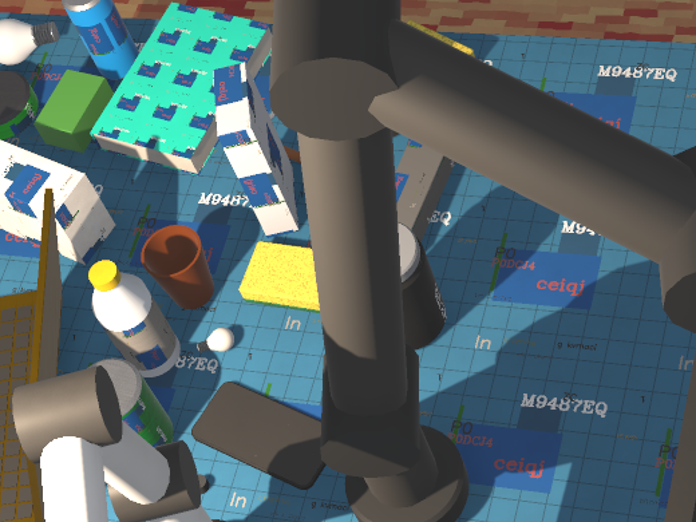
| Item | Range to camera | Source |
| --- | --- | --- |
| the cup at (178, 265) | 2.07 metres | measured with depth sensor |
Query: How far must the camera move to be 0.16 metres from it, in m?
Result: 1.91 metres
